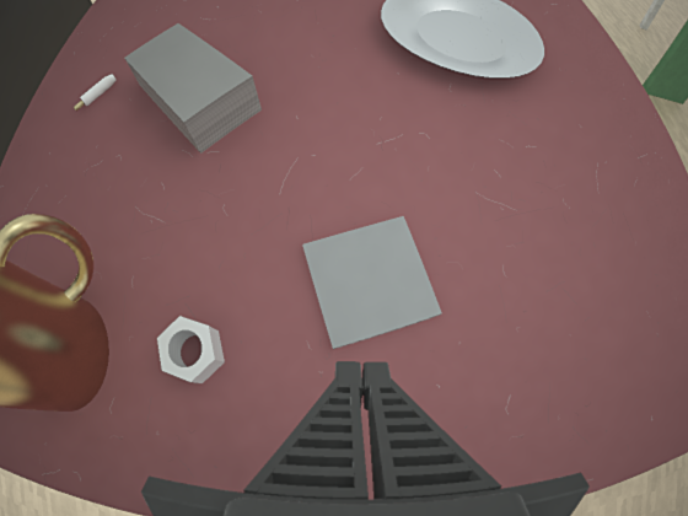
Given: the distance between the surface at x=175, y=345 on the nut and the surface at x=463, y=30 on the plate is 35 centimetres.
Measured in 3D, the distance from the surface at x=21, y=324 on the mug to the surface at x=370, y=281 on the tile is 18 centimetres.
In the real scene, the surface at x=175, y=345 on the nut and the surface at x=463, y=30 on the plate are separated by 35 centimetres, point to point.
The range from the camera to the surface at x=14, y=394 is 12 centimetres.
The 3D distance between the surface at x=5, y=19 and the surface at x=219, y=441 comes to 82 centimetres.
